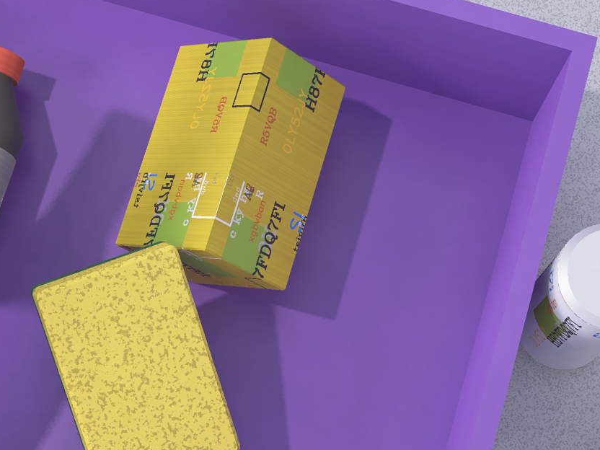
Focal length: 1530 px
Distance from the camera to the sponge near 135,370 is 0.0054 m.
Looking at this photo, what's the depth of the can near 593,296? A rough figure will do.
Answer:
about 0.73 m
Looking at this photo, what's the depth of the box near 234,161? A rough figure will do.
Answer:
about 0.78 m
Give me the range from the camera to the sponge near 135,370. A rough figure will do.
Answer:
Roughly 0.77 m. The 0.0054 m figure must have the wrong number or unit.
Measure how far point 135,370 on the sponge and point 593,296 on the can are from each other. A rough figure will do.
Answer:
about 0.23 m
